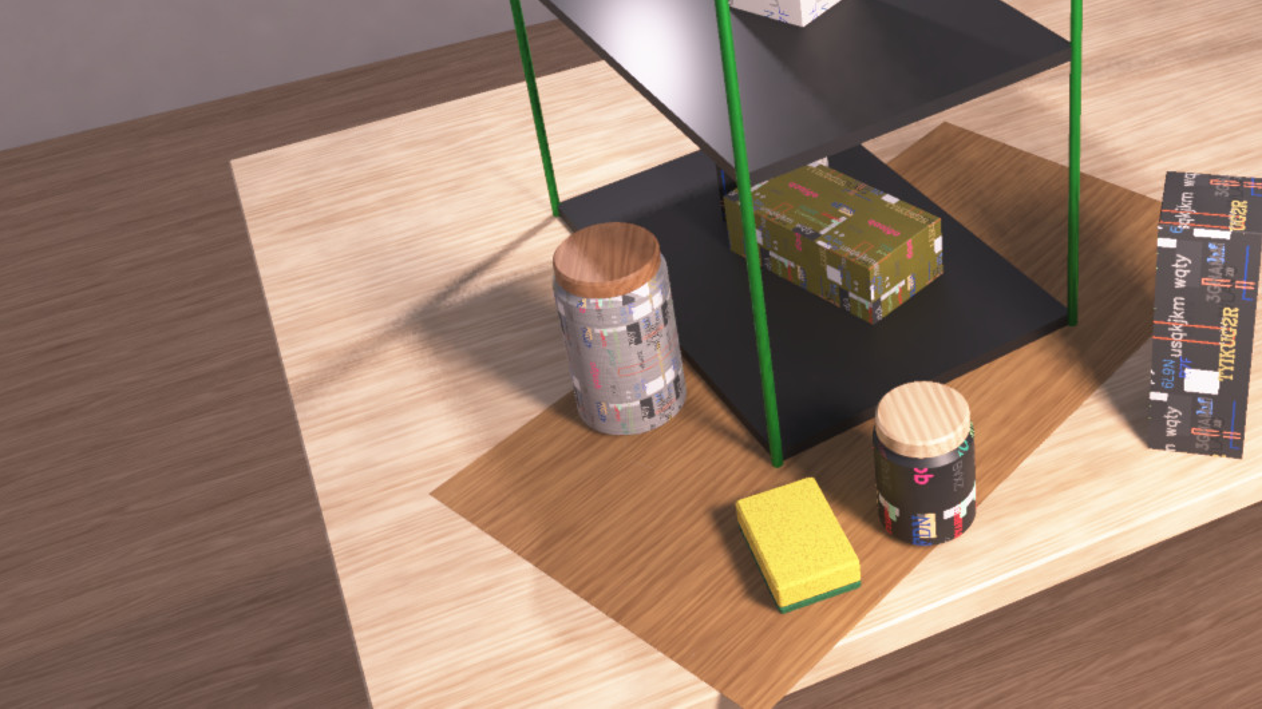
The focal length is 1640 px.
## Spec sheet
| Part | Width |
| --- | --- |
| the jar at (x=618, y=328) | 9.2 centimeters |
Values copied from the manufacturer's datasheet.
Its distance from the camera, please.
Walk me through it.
Actual size ≈ 9.2 cm (given)
Edges: (564, 339), (673, 318)
Size in the image = sqrt((673 - 564)^2 + (339 - 318)^2) = 111 px
Distance = focal length * actual size / size in the image = 1640 * 9.2 / 111 = 135.9 cm
